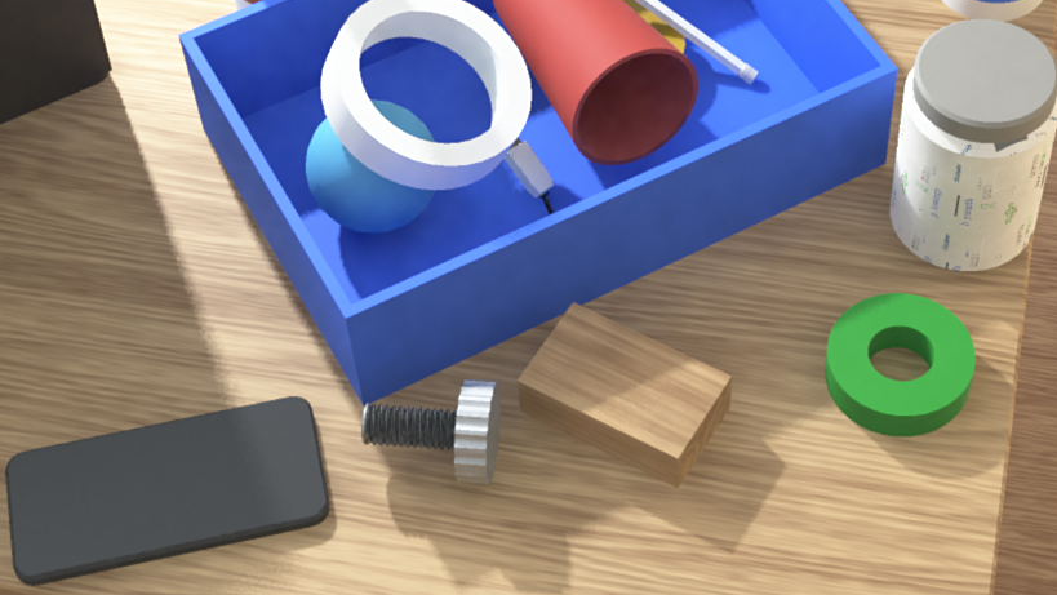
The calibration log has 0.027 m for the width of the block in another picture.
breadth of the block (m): 0.058
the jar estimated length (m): 0.128
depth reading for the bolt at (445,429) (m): 1.026
